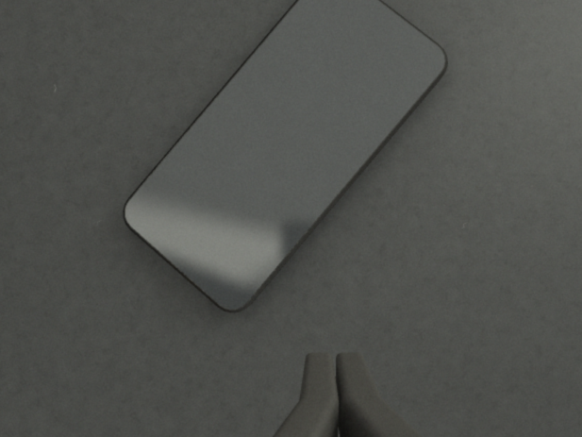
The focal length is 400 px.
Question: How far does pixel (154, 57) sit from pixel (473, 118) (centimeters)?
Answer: 15.6 cm

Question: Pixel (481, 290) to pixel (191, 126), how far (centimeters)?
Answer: 15.2 cm

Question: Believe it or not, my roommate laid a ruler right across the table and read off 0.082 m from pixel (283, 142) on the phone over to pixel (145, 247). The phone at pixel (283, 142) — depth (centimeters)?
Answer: 18 cm

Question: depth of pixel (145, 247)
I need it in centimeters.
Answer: 18.9 cm

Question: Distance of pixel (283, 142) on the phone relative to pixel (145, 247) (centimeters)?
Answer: 8.2 cm

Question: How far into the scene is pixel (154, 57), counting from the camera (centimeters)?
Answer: 19.4 cm

